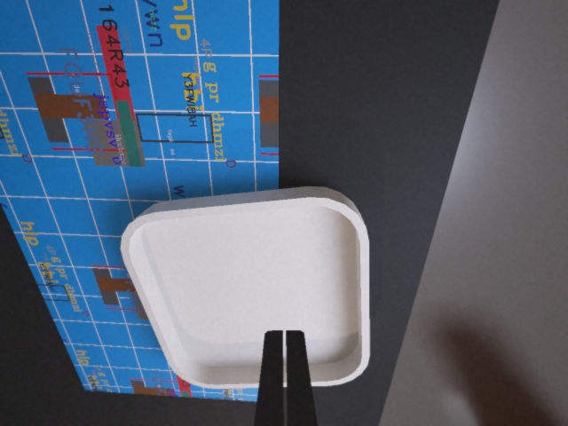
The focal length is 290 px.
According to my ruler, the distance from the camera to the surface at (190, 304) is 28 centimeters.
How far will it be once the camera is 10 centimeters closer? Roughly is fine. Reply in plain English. That comes to 18 centimeters.
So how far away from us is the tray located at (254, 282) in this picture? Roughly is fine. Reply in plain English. That's 26 centimeters.
